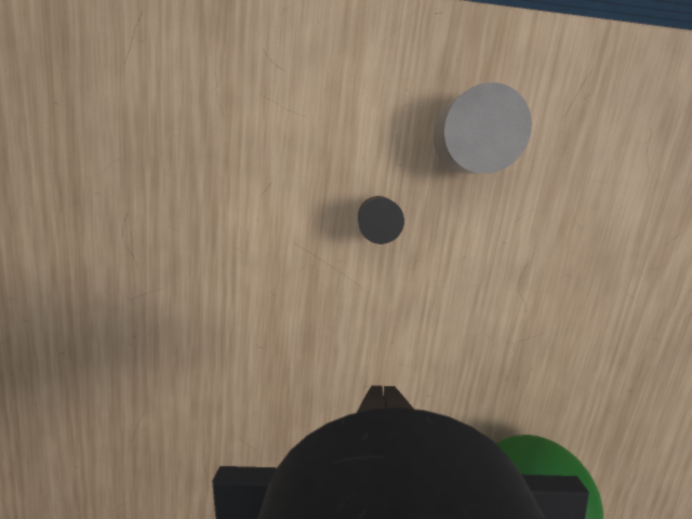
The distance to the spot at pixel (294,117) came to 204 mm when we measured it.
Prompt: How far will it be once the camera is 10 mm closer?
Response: 194 mm.

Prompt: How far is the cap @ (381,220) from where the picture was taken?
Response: 192 mm.

